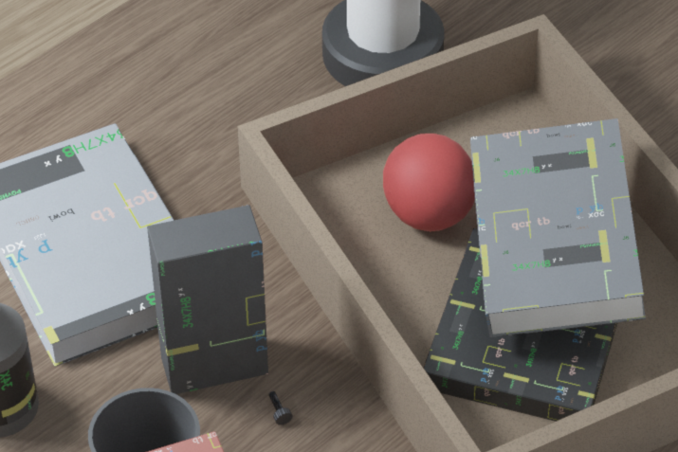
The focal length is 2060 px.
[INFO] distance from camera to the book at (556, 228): 5 ft
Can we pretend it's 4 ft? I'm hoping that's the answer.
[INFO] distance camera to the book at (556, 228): 5 ft
